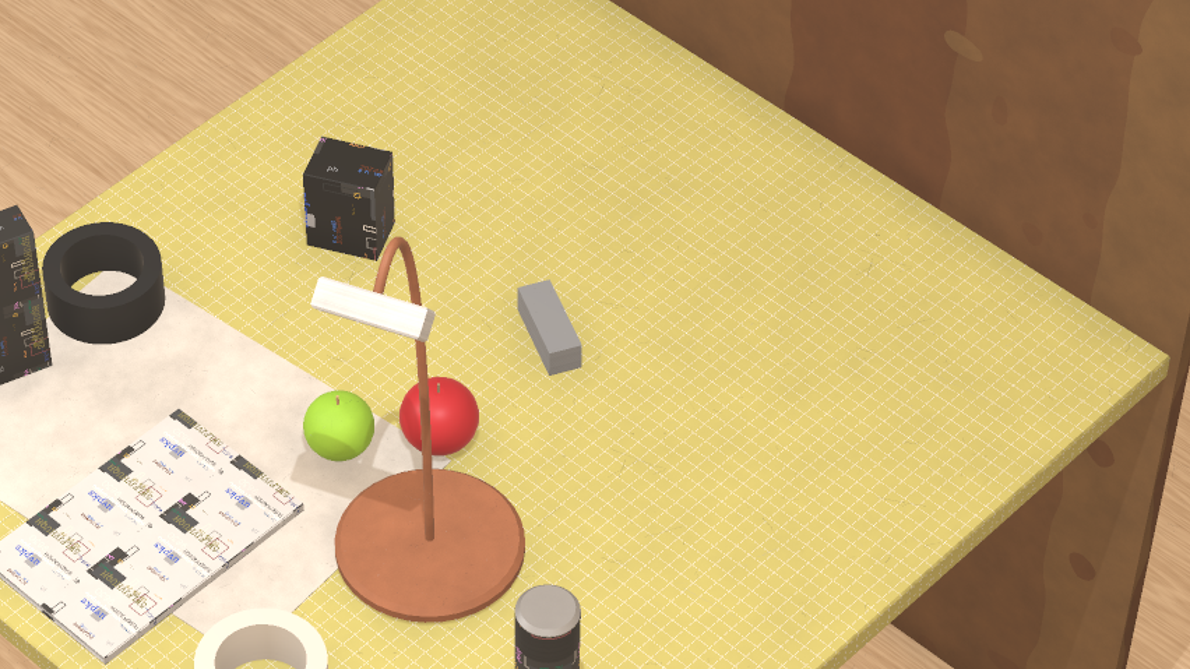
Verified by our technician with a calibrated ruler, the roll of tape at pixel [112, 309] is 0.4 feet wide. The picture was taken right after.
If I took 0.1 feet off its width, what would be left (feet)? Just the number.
0.3
